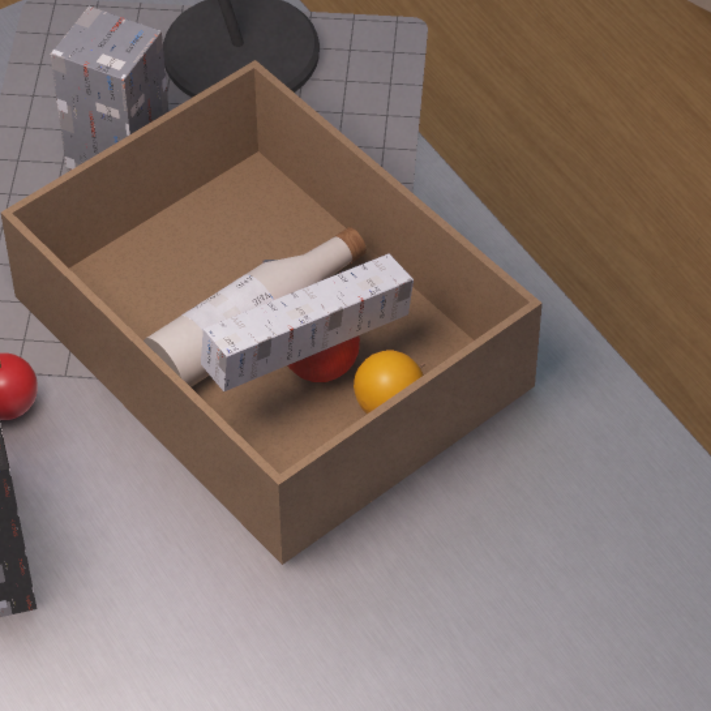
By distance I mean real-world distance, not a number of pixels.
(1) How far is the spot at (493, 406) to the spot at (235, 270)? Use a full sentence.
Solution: From the spot at (493, 406) to the spot at (235, 270) it is 29 centimetres.
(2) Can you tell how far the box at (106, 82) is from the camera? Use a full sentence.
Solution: The depth of the box at (106, 82) is 222 centimetres.
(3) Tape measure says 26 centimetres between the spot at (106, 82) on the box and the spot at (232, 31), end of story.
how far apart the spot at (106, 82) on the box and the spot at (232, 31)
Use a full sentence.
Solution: As the crow flies, the spot at (106, 82) on the box to the spot at (232, 31) is 26 centimetres.
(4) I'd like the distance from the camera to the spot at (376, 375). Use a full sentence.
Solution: The camera depth at the spot at (376, 375) is 206 centimetres.
